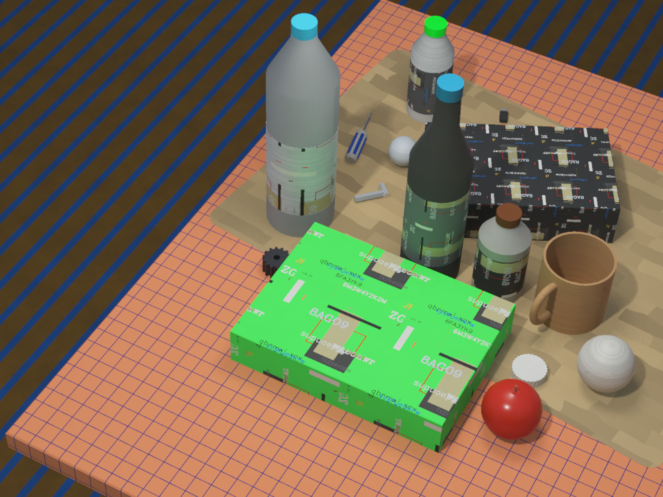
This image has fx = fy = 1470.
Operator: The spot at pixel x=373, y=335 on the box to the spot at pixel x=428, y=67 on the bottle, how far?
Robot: About 1.4 feet.
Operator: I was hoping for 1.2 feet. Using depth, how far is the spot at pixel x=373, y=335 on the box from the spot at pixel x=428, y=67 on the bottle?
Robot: About 1.4 feet.
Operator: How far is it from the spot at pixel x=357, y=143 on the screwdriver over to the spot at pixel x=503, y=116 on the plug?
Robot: About 0.7 feet.
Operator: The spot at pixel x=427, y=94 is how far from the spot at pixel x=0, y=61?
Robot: About 5.1 feet.
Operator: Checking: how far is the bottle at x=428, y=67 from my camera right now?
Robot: About 6.4 feet.
